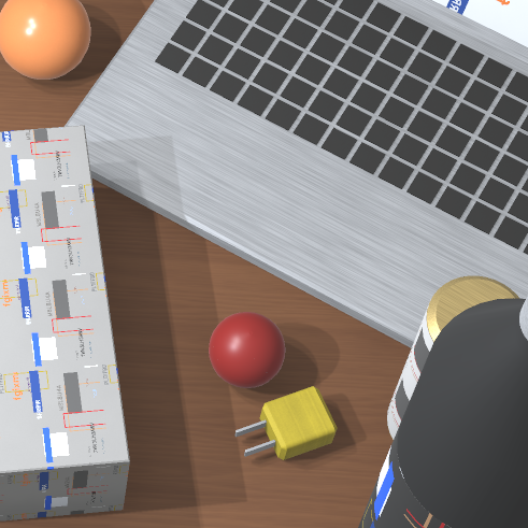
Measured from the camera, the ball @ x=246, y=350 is 1.205 m away.
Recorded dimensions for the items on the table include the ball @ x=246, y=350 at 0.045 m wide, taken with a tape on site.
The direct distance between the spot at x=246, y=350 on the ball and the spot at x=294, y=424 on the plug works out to 0.053 m.
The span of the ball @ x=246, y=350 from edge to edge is 0.045 m.
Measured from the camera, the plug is 1.309 m away.
